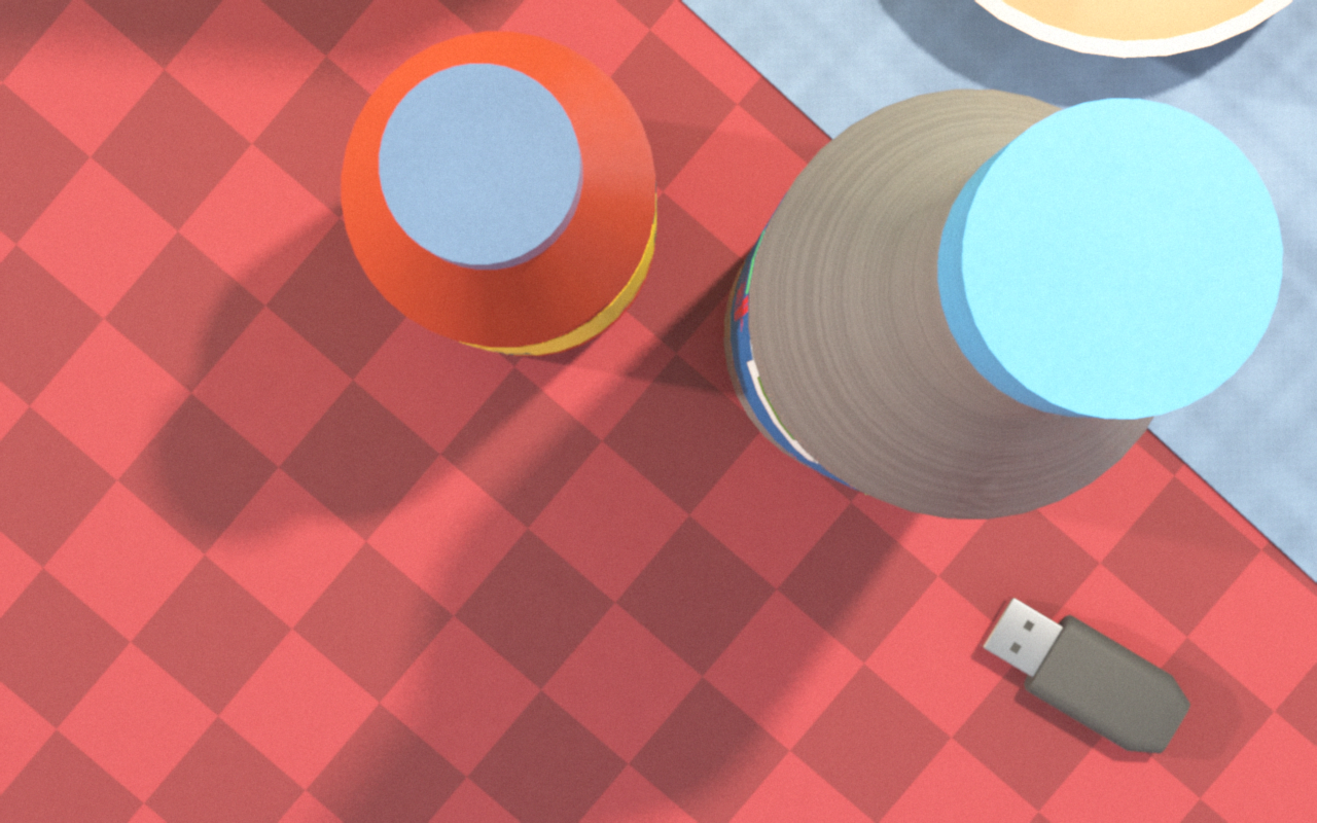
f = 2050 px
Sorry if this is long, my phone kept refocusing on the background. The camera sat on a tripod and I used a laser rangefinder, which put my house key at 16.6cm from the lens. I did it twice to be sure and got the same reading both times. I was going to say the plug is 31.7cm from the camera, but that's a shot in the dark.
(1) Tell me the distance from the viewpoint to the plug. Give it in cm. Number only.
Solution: 41.5
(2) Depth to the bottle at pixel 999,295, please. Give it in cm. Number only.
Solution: 19.2
